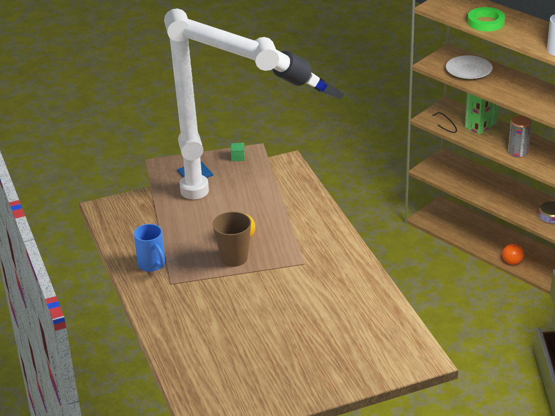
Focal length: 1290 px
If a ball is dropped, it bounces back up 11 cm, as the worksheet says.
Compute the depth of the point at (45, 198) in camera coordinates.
480 cm
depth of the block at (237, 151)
332 cm
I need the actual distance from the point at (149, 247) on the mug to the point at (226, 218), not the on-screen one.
19 cm
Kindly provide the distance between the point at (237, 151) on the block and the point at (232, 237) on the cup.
45 cm
